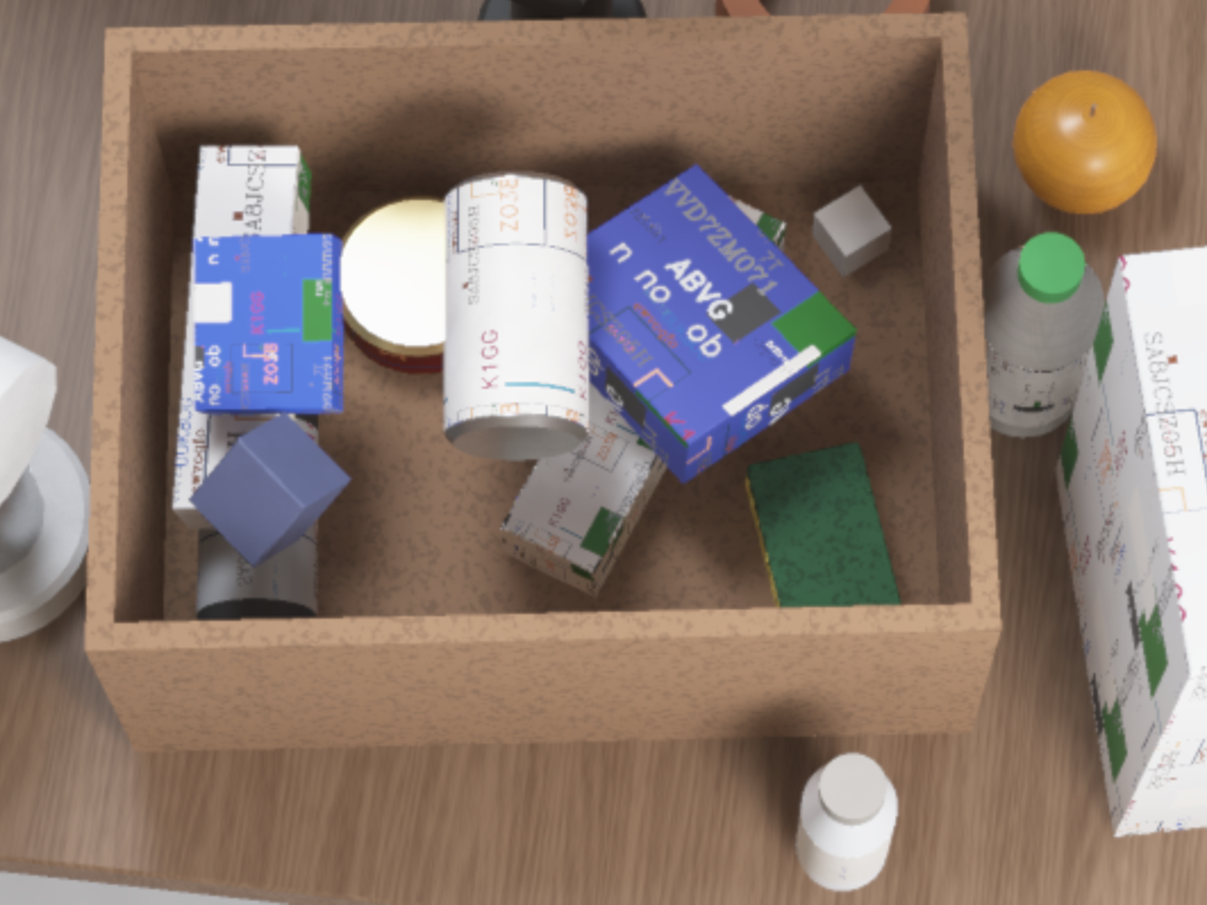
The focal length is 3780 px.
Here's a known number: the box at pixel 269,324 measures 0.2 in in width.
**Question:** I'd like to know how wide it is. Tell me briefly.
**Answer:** About 0.2 feet, going by the photo. Is 0.2 in a typo?

